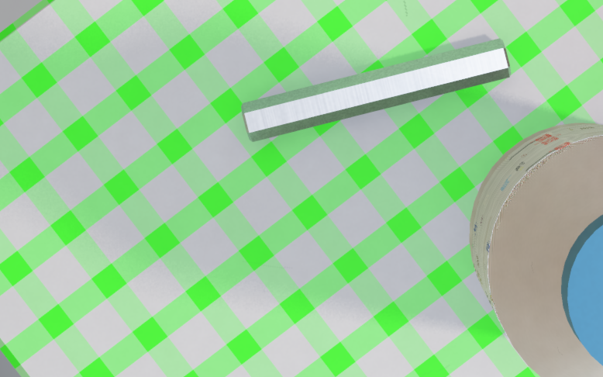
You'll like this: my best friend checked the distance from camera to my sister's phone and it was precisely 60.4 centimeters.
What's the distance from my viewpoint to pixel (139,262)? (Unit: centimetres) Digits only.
53.8

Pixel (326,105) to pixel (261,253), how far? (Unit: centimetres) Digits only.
3.8

